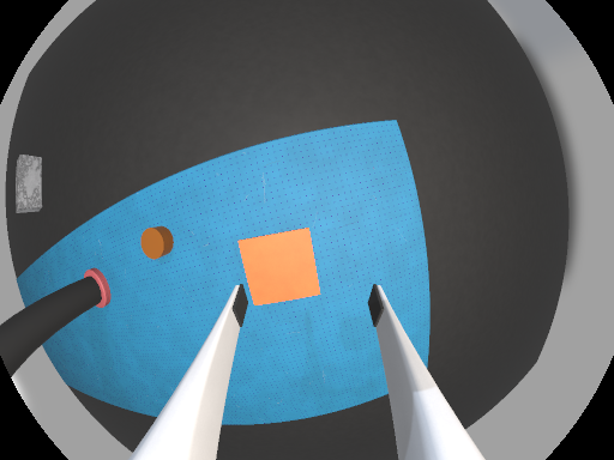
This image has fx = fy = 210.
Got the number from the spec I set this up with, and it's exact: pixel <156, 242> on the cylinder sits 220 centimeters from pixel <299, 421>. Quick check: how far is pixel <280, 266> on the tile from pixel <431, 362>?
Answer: It comes to 210.5 centimeters.
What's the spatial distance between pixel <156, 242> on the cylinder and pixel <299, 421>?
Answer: The stated value is 220 centimeters.
